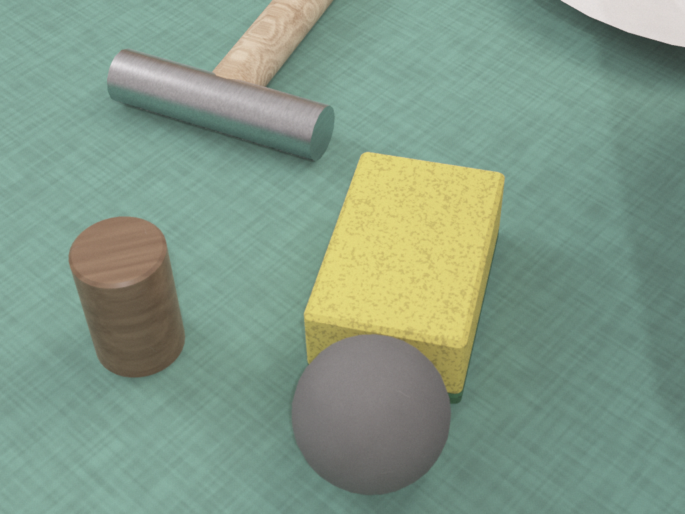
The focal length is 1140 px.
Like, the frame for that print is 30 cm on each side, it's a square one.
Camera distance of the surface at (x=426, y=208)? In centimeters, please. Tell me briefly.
Its depth is about 46.1 centimetres.
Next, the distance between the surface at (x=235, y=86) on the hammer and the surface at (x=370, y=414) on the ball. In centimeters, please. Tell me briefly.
Somewhere around 21.4 centimetres.
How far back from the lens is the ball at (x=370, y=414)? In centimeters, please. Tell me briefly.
Depth: 37.8 centimetres.
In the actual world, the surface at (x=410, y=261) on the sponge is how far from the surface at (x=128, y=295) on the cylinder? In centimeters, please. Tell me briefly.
Around 10.8 centimetres, point to point.
